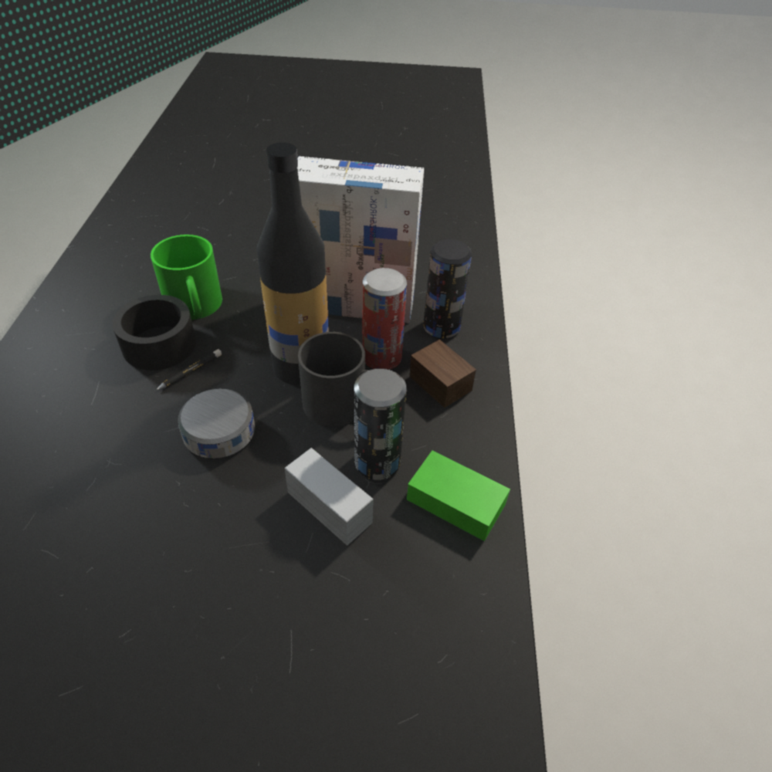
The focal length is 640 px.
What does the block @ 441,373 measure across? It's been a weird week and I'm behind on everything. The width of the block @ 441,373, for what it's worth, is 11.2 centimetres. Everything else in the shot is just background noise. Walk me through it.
Physical size = 11.2 cm (your figure)
No estimate is needed, so the answer is 11.2 cm.
